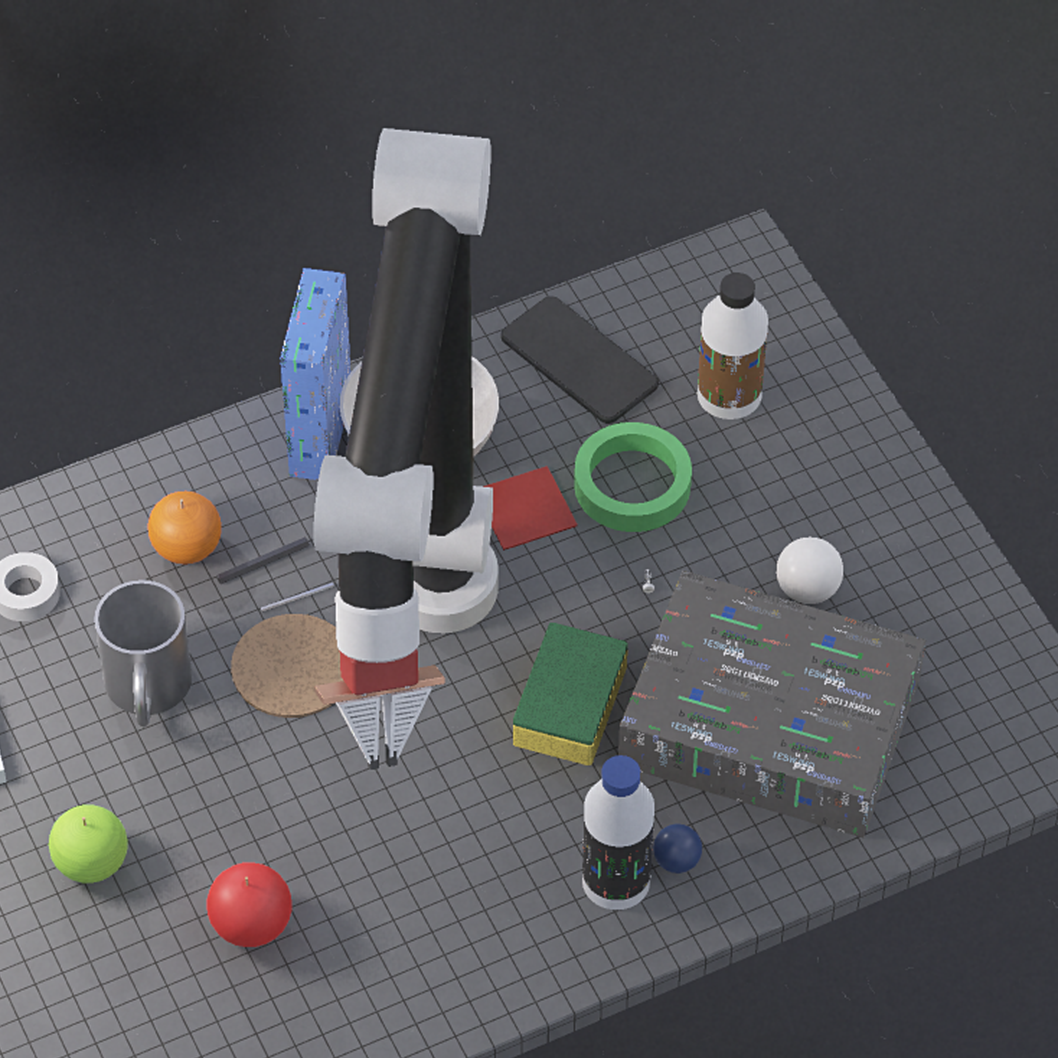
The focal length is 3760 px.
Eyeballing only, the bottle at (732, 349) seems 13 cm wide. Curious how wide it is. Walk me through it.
Distance ≈ 326.0 cm
Edge pixels: (701, 343), (764, 348)
Span in the image = sqrt((764 - 701)^2 + (348 - 343)^2) = 63 px
True span = distance * span in the image / focal length = 326.0 * 63 / 3760 = 5.5 cm
